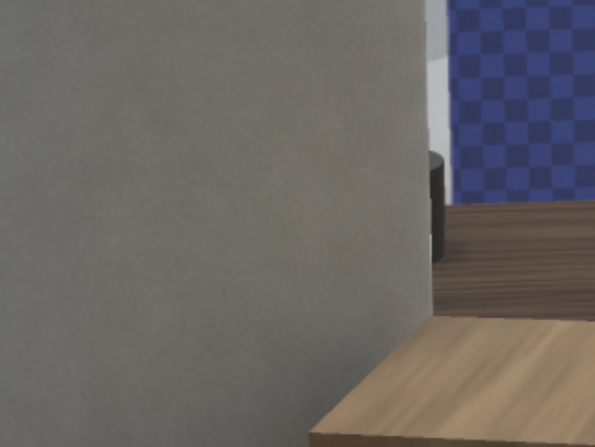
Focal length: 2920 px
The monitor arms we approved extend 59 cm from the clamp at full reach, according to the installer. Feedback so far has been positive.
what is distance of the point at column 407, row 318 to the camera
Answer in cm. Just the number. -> 35
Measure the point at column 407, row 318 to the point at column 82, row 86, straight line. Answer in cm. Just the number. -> 5.5
